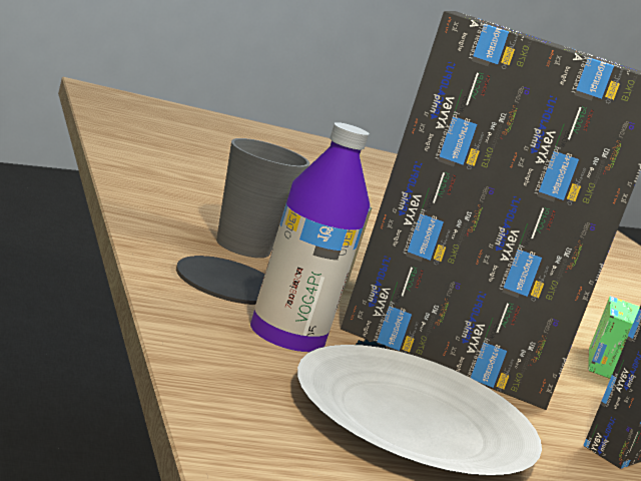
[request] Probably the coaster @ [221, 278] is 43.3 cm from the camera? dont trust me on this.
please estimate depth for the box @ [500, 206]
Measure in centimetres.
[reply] approx. 93 cm
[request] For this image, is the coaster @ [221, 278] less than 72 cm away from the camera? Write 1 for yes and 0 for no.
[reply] 0
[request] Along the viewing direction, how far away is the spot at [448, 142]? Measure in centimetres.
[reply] approx. 93.2 cm
